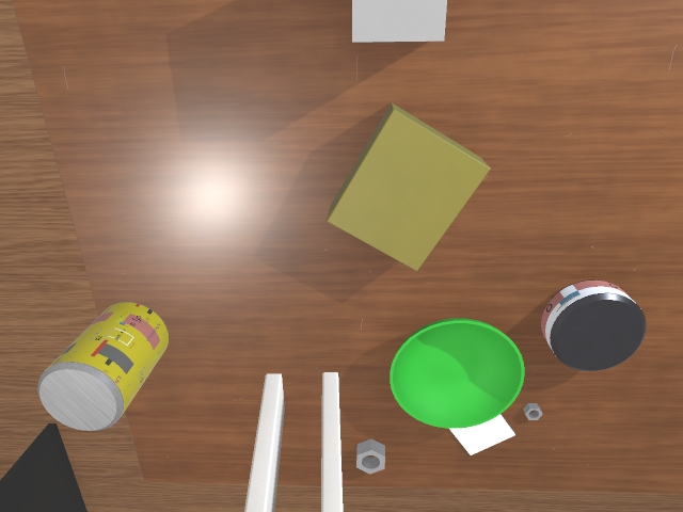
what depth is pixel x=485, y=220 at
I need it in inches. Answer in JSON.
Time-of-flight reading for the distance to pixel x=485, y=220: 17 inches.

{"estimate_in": 17}

